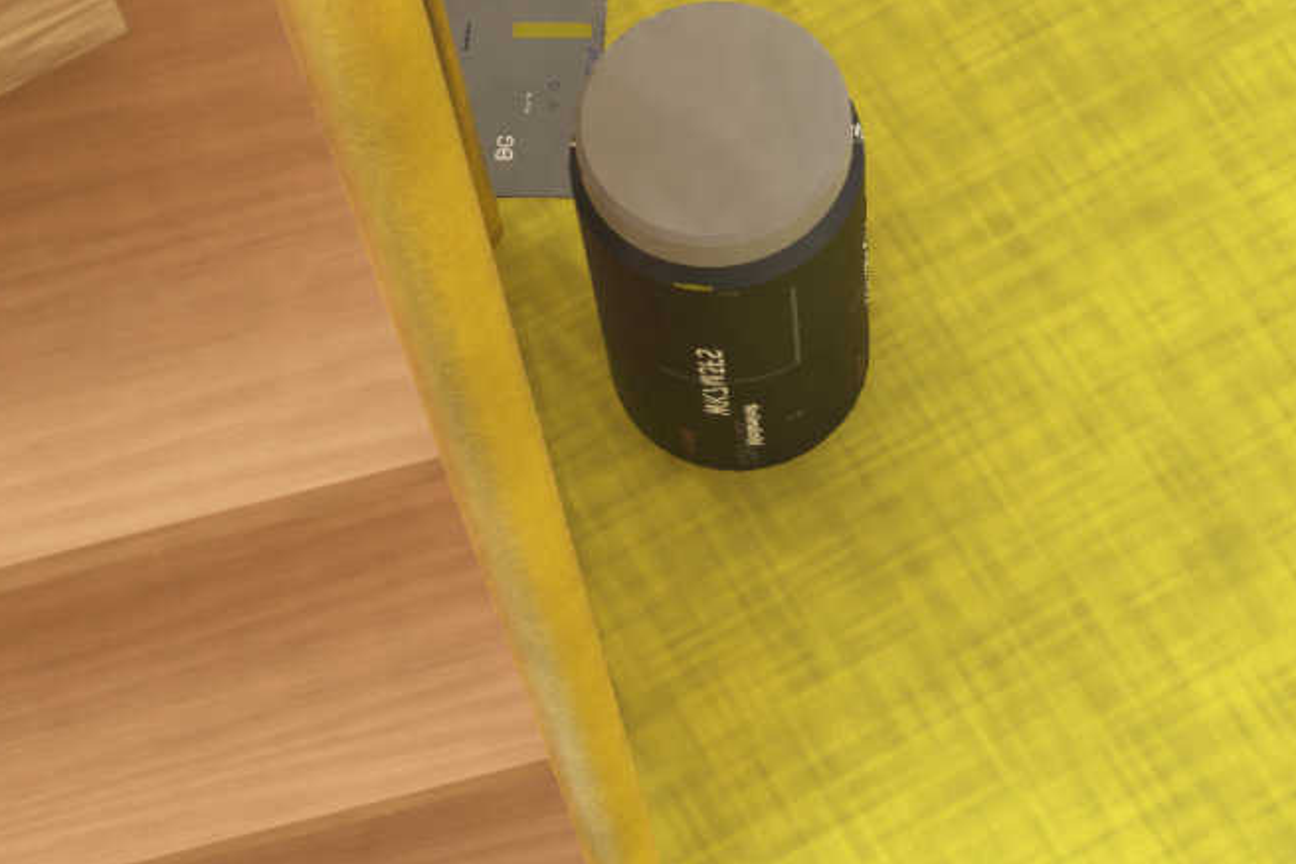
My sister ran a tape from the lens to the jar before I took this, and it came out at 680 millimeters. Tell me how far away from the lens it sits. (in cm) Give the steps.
Depth = 68.0 cm (from the question)
So the depth is 68.0 cm.
